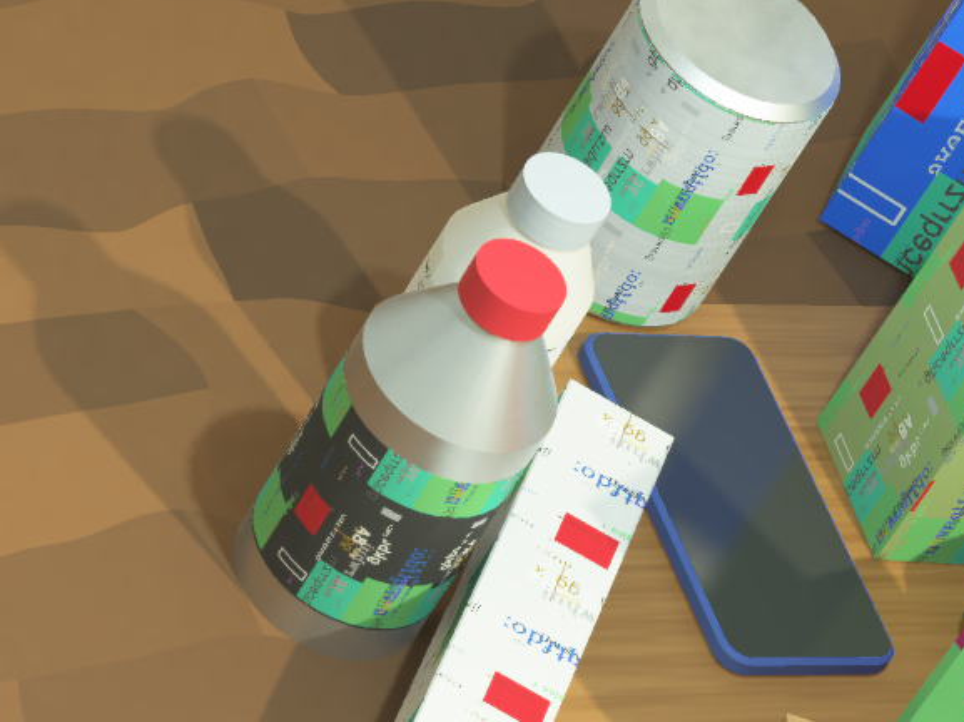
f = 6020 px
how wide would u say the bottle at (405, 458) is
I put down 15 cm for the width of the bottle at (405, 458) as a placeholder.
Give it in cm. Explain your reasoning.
Depth: about 182.2 cm
Endpoints: (327, 387), (502, 500)
Size in pixels = sqrt((502 - 327)^2 + (500 - 387)^2) = 208 px
Physical size = depth * size in pixels / focal length = 182.2 * 208 / 6020 = 6.3 cm
